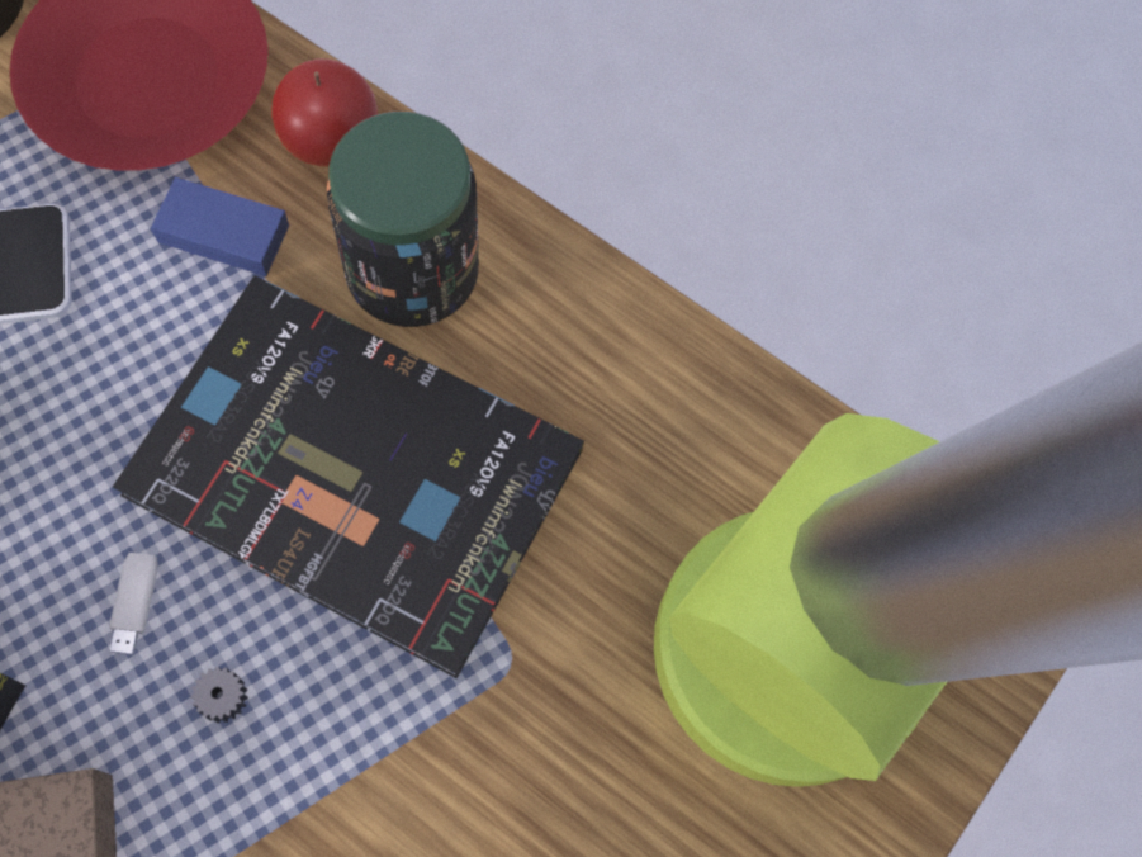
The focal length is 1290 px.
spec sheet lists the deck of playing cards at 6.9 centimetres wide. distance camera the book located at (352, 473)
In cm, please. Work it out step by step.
Physical size ≈ 14.7 cm
Opposite edges: (284, 585), (410, 353)
Apparent size = √((410 − 284)² + (585 − 353)²) = 264 px
Depth = focal length × physical size / apparent size = 1290 × 14.7 / 264 = 71.8 cm
